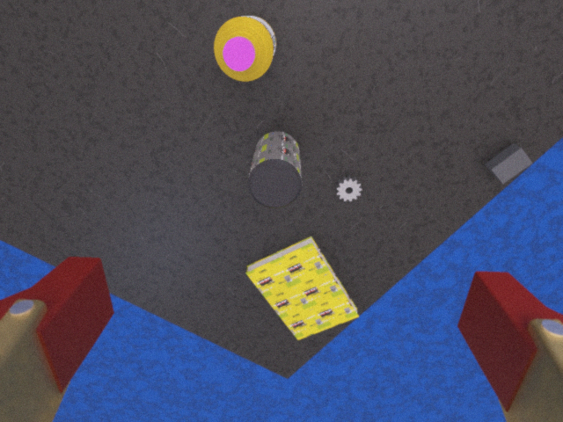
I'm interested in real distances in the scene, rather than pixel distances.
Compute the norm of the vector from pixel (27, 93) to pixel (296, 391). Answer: Somewhere around 2040 millimeters.
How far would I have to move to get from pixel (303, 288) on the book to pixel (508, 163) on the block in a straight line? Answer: I'd say 380 millimeters.
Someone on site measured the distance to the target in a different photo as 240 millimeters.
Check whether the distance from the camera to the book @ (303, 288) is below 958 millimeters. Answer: yes
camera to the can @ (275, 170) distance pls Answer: I'd say 426 millimeters.
